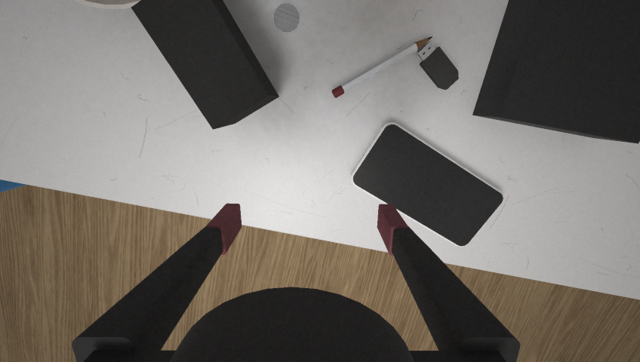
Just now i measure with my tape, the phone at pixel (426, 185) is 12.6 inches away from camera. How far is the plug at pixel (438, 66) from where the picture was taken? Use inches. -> 11.3
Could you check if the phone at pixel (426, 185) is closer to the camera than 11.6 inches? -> Nope.
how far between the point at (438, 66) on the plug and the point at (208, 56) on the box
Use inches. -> 8.7
